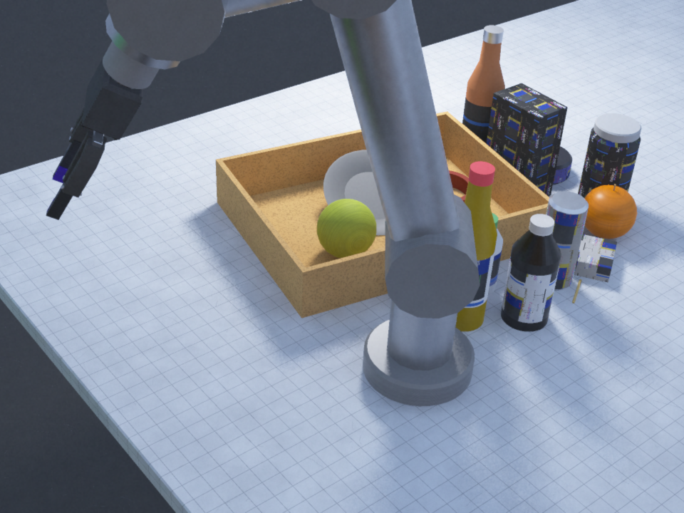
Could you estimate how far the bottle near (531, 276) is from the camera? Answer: approx. 129.1cm
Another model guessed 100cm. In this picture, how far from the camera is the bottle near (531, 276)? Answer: approx. 129.1cm
